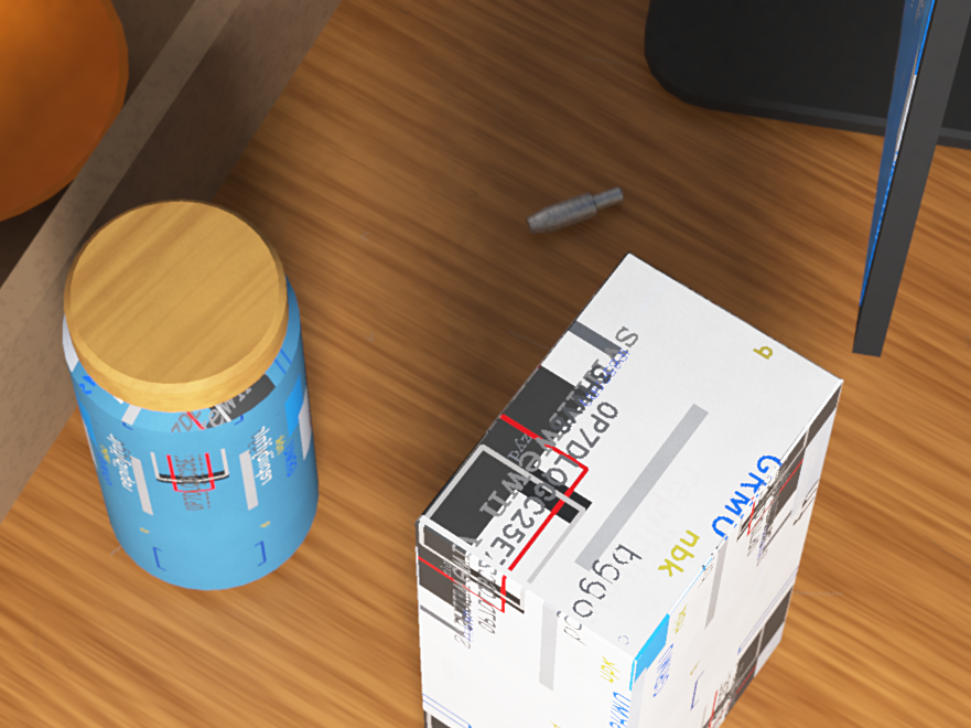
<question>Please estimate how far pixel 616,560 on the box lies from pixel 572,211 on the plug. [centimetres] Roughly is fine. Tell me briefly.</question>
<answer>They're about 26cm apart.</answer>
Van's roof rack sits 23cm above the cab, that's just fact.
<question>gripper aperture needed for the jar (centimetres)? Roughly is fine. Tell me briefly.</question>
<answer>I'd estimate 7cm.</answer>
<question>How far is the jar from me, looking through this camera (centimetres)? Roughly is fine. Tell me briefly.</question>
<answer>Estimated at 79cm.</answer>
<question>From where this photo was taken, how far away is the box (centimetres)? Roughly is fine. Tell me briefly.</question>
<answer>73cm from the camera.</answer>
